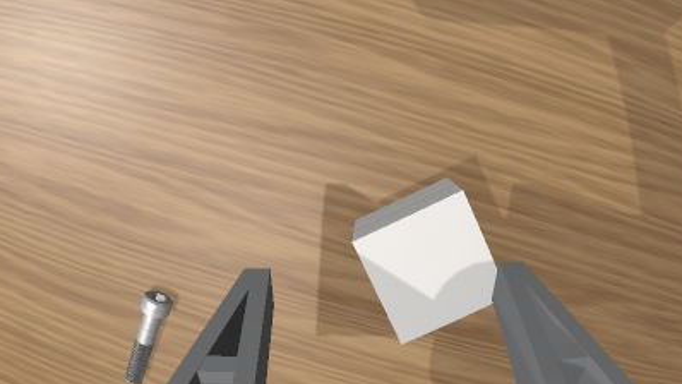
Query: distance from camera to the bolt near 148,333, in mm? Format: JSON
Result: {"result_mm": 161}
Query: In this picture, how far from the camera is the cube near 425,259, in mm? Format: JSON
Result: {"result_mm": 132}
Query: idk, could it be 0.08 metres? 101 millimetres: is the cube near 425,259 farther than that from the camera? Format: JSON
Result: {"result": true}
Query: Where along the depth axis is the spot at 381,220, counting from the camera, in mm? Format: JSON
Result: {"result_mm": 142}
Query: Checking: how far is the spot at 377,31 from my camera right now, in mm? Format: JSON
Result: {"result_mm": 153}
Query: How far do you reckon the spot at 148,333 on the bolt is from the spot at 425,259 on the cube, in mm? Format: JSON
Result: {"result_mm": 87}
